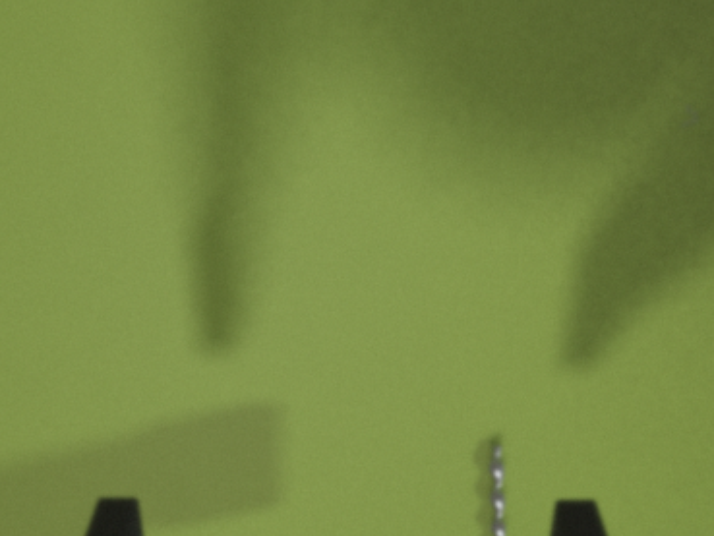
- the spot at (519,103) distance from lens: 0.151 m
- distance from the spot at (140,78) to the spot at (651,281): 0.097 m
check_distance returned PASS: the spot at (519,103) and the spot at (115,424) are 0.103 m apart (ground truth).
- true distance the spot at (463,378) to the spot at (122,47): 0.087 m
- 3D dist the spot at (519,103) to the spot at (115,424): 0.103 m
